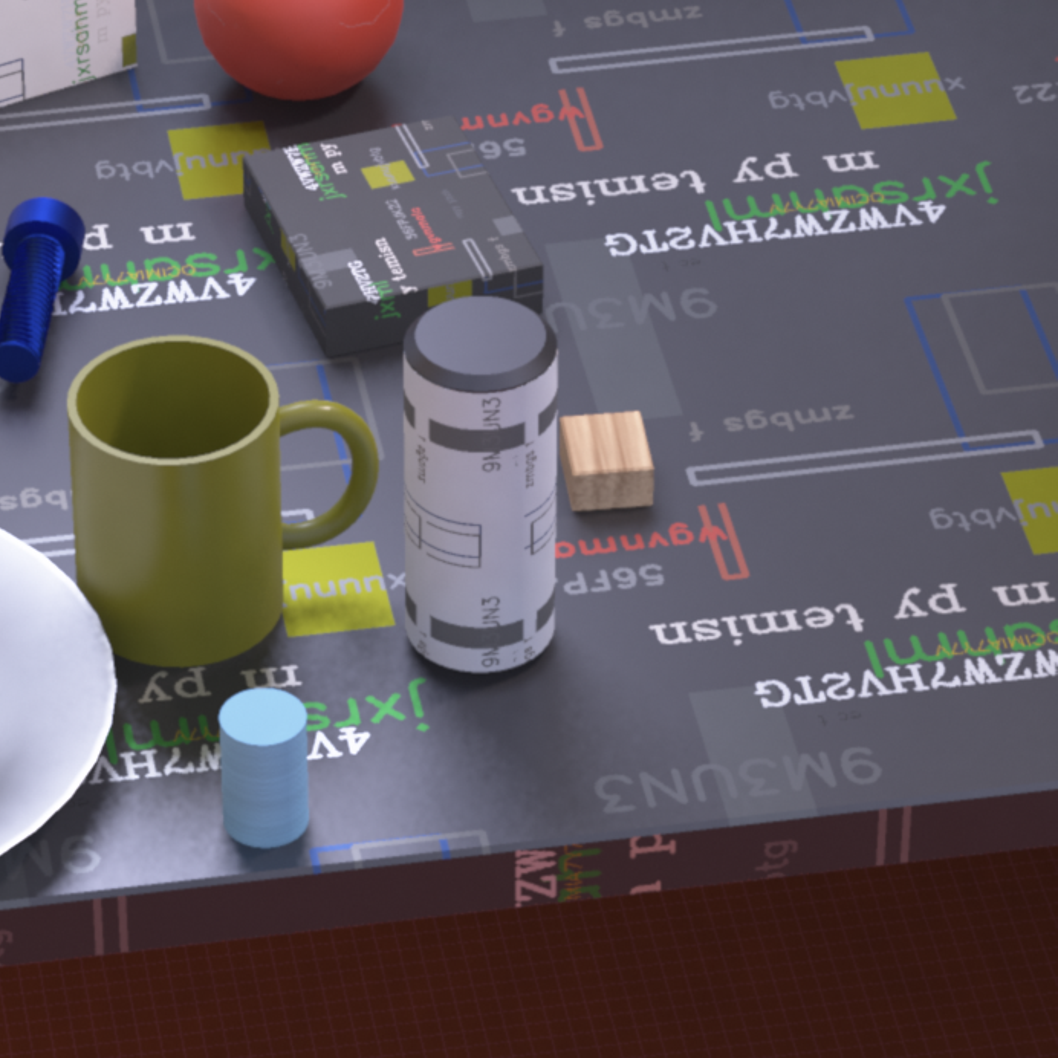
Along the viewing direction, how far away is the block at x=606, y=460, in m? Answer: 2.14 m
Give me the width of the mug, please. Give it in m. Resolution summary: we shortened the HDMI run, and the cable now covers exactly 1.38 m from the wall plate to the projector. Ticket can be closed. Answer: 0.11 m
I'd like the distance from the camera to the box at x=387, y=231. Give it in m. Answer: 2.25 m
